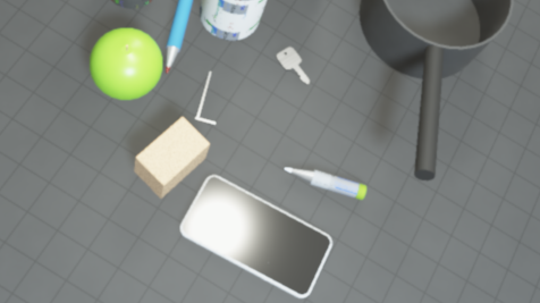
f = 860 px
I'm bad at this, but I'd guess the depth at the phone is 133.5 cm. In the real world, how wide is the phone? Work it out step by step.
Depth ≈ 93.5 cm
Opposite edges: (241, 266), (273, 206)
Apparent size = √((273 - 241)² + (266 - 206)²) = 68 px
Real size = depth × apparent size / focal length = 93.5 × 68 / 860 = 7.4 cm
